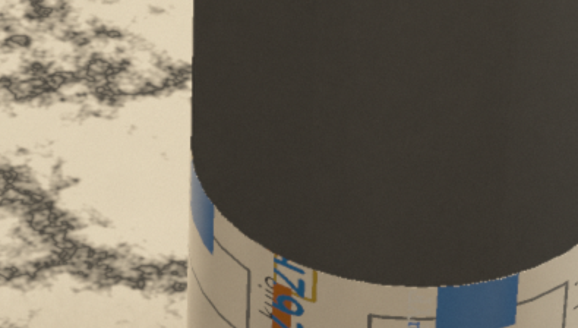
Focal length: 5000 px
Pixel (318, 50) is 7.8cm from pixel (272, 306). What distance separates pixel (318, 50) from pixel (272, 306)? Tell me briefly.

It's 7.8cm, as stated.

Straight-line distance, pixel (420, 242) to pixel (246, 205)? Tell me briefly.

It comes to 4.3cm.

